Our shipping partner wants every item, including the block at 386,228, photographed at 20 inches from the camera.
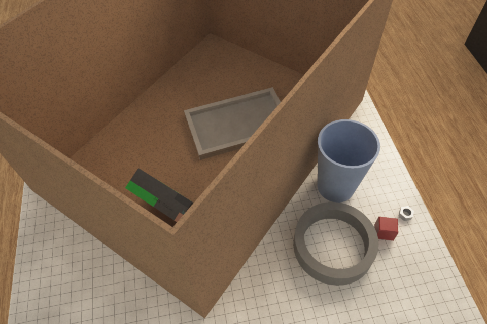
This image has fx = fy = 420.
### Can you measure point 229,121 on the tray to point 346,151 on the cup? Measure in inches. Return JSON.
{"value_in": 7.1}

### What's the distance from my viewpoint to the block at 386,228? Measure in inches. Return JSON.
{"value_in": 19.9}

